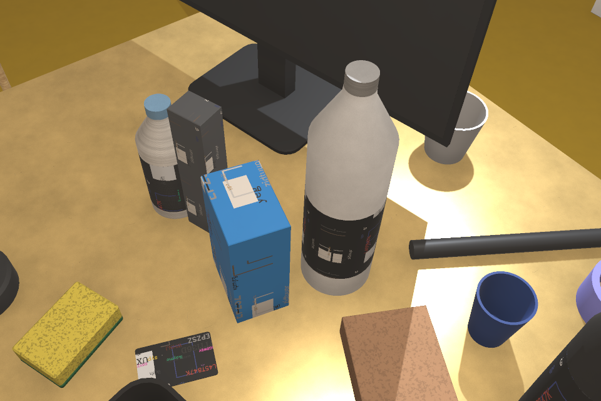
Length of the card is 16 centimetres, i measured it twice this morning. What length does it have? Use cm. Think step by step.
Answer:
Physical size ≈ 16.0 cm, as given
There's nothing to calculate: the length is 16.0 cm.
